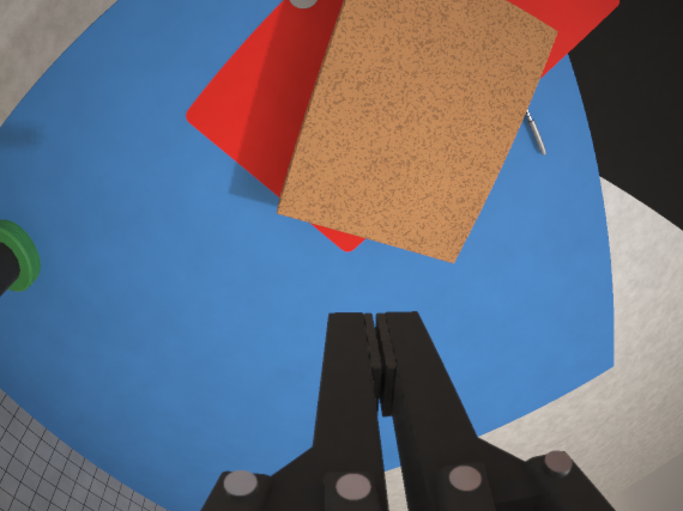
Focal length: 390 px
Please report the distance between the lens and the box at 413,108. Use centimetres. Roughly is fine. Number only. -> 27
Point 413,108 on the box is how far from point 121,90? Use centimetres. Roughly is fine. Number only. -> 25
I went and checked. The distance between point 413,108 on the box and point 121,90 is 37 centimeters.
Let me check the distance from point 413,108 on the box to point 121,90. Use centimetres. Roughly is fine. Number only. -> 37
